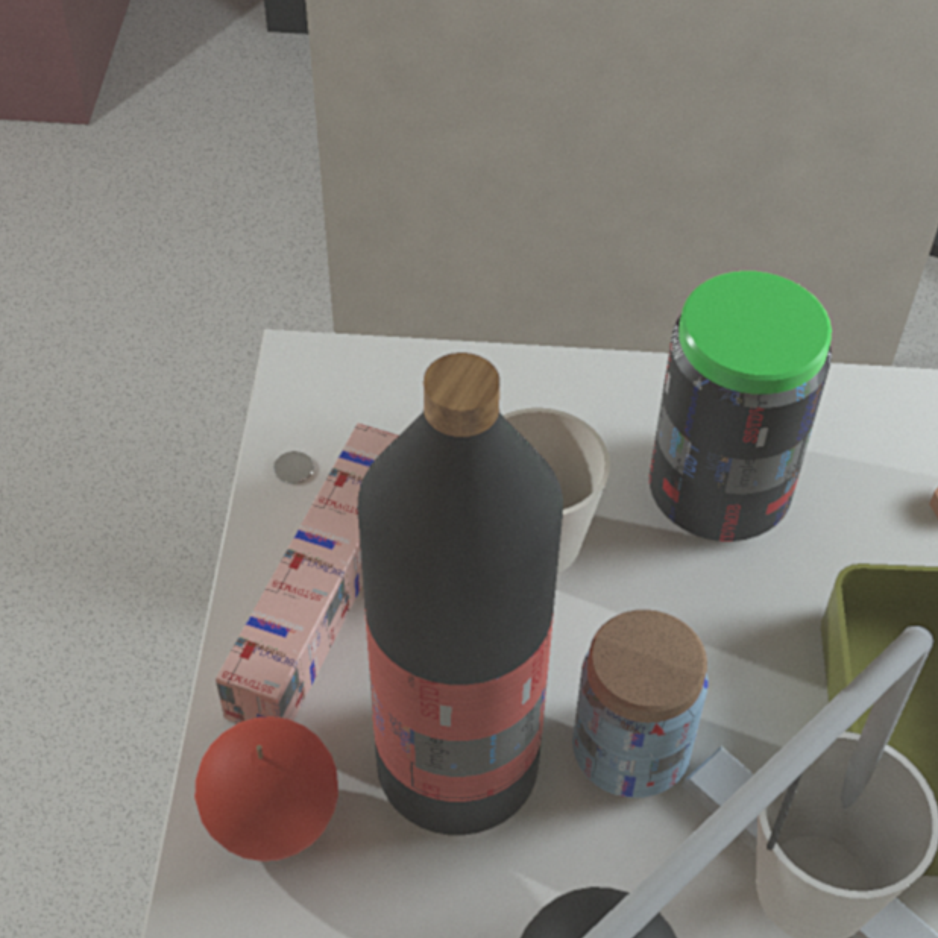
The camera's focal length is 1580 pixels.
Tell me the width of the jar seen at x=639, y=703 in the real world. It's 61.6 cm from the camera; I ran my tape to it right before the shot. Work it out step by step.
Distance ≈ 61.6 cm (as stated)
Edge pixels: (579, 694), (701, 712)
Size in the image = √((701 − 579)² + (712 − 694)²) = 123 px
Physical size = distance × size in the image ÷ focal length = 61.6 × 123 ÷ 1580 = 4.8 cm
